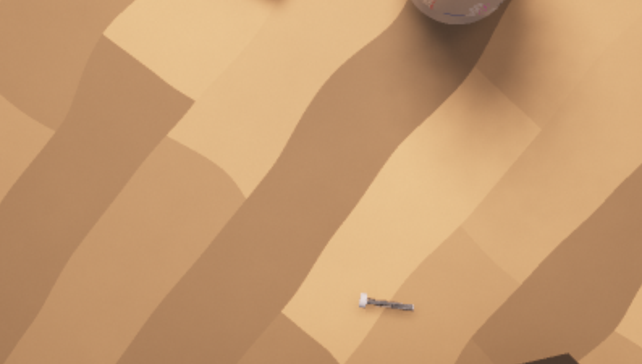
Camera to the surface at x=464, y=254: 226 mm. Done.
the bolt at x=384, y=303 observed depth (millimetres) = 226
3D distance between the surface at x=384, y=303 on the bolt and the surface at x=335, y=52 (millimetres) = 102
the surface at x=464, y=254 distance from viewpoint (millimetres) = 226
